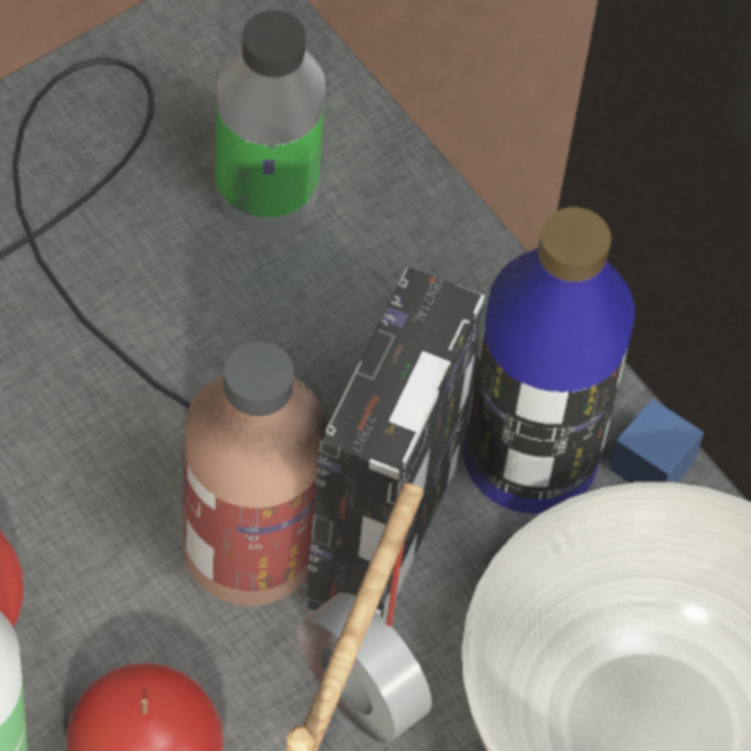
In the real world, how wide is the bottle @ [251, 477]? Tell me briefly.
Width-wise, the bottle @ [251, 477] comes in at 0.06 m.
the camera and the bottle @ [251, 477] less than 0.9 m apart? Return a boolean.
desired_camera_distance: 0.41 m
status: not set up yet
false
